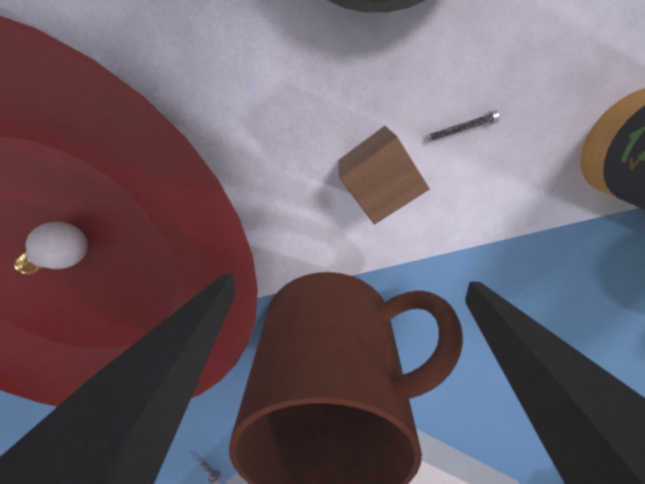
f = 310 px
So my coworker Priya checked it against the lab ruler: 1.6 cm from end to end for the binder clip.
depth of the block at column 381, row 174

12.7 cm

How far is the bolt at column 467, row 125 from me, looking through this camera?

14.5 cm

